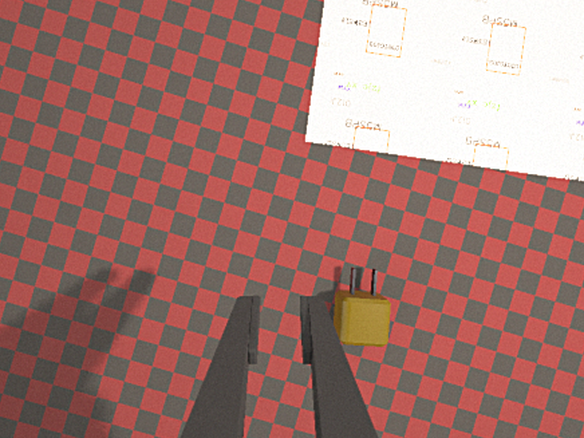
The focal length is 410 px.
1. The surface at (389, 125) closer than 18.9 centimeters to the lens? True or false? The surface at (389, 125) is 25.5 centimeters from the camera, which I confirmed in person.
False
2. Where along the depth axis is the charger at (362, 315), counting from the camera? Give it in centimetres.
22.7
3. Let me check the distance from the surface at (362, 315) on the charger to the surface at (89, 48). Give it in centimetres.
22.6
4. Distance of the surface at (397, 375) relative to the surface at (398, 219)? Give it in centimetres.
9.8
